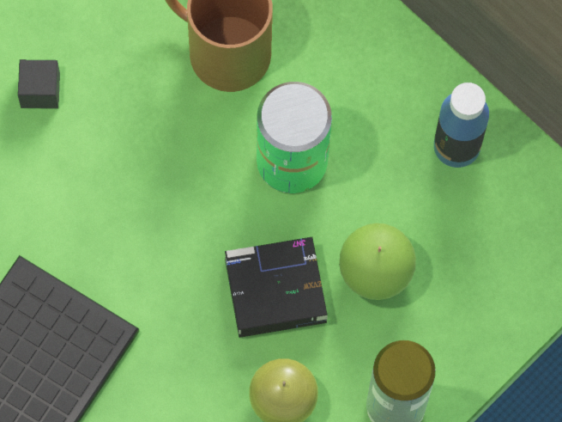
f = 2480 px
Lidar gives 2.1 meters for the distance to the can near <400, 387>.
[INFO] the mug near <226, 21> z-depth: 2.34 meters
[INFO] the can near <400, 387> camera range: 2.1 meters
